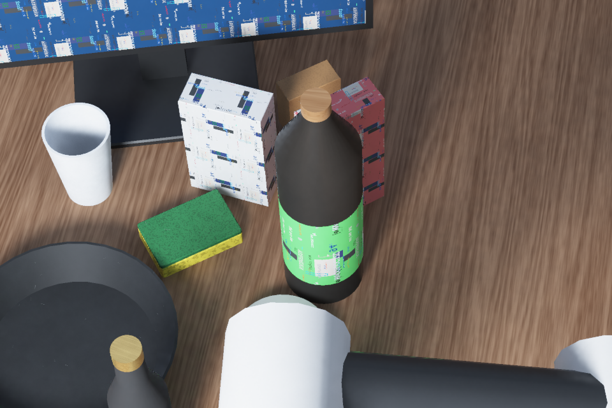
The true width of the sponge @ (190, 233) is 0.07 m.
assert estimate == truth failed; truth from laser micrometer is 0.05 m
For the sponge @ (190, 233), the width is 0.05 m.
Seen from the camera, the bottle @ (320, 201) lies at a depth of 1.23 m.
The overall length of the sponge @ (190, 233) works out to 0.08 m.
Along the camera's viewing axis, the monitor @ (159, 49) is 1.43 m out.
